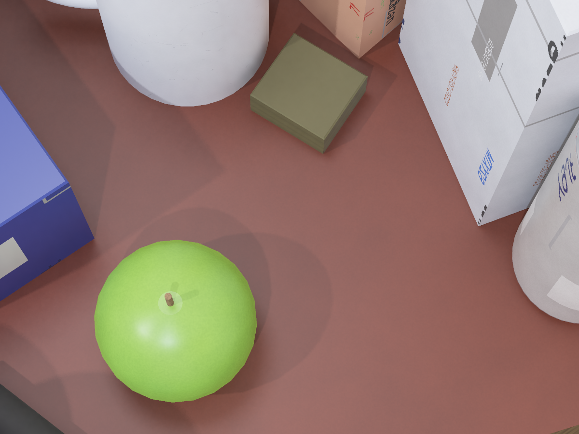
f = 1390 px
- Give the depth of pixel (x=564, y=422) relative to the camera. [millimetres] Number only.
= 535
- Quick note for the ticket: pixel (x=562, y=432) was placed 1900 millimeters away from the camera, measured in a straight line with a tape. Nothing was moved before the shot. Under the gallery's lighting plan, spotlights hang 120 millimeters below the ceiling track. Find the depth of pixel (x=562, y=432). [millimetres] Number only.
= 1900
